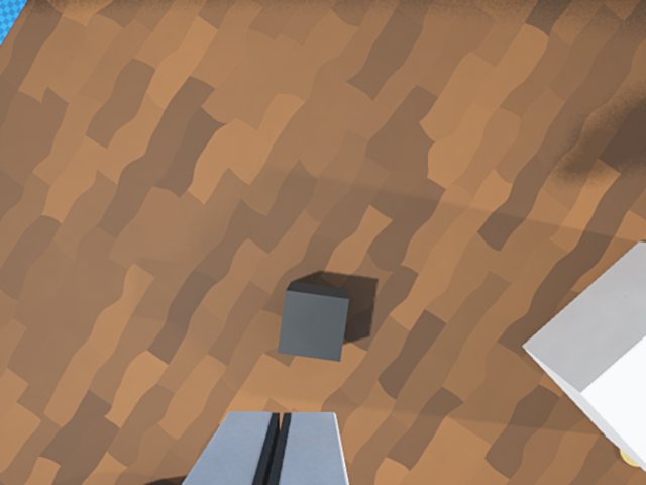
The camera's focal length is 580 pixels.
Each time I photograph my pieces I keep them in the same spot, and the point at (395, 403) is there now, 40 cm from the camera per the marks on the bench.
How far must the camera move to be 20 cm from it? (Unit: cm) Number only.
20
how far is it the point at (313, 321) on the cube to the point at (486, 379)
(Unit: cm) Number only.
13.1
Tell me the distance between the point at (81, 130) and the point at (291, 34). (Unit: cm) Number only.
15.5
